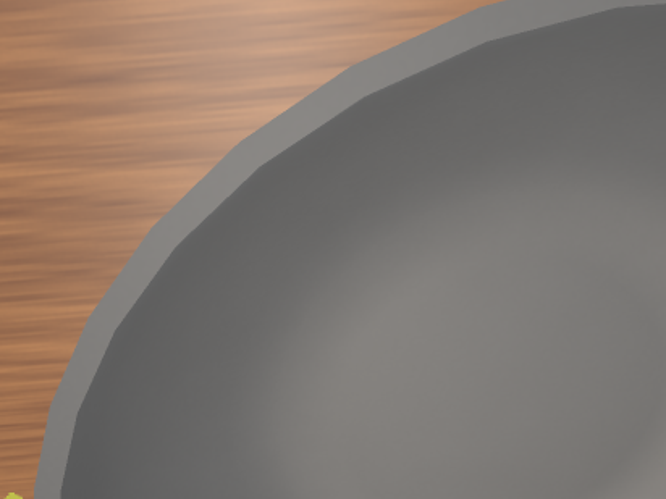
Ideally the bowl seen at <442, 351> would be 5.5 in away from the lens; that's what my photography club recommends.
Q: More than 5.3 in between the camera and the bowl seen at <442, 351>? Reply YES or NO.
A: NO
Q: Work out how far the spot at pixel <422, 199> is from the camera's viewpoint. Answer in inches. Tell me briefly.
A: Along the camera's viewing axis, the spot at pixel <422, 199> is 4 in out.
